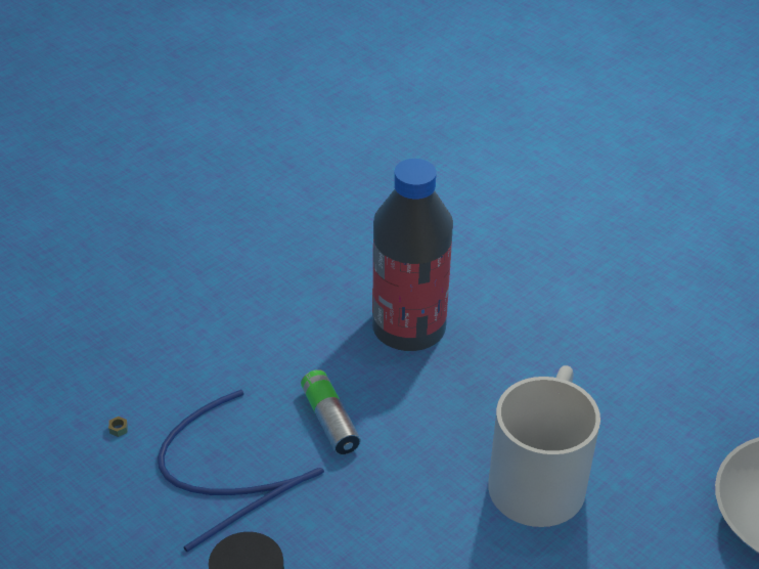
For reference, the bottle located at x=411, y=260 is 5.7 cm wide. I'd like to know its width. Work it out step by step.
True span ~ 5.7 cm (given)
There's nothing to calculate: the width is 5.7 cm.
